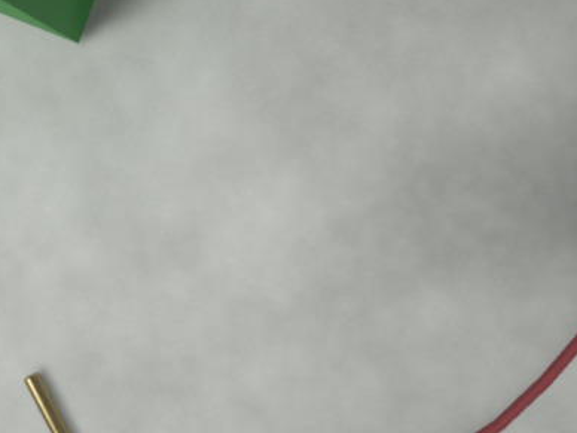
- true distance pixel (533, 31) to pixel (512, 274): 102 mm.
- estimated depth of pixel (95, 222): 271 mm.
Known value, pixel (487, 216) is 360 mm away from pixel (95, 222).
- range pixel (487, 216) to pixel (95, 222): 360 mm.
